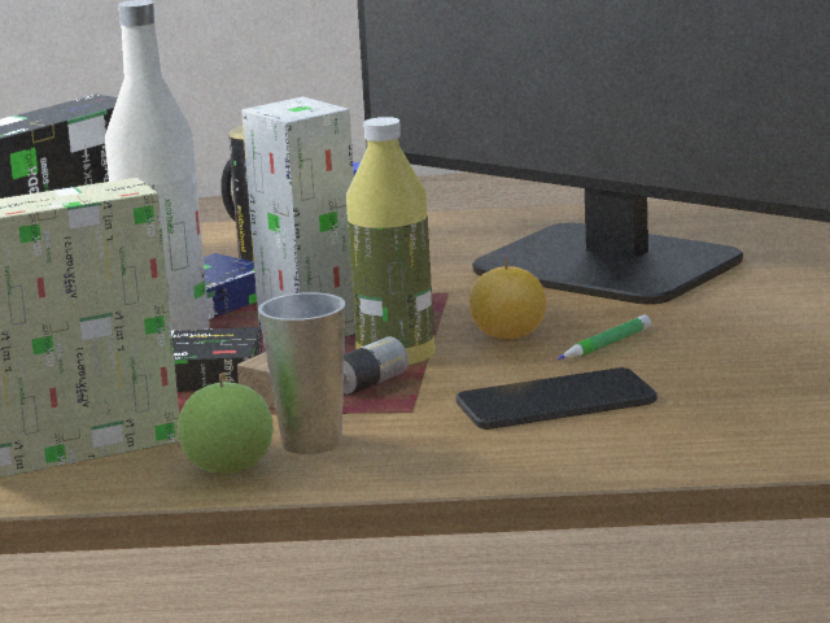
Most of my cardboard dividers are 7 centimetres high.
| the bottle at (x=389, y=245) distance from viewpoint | 184 centimetres |
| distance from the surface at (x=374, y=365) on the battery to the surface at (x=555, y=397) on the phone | 16 centimetres |
